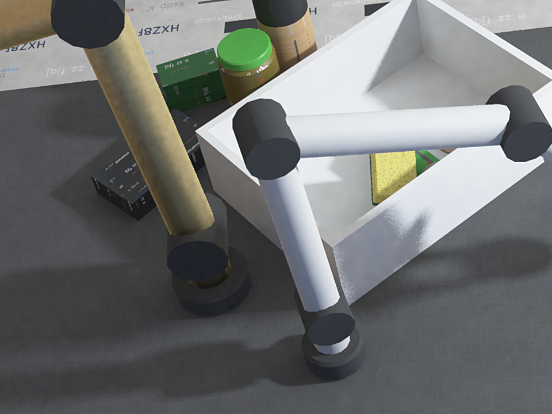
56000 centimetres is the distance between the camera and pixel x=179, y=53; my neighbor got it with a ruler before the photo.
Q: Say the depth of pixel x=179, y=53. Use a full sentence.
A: About 354 centimetres, going by the photo. Is 56000 centimetres a typo?
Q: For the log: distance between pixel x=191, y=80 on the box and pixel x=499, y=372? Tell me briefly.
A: They're about 67 centimetres apart.
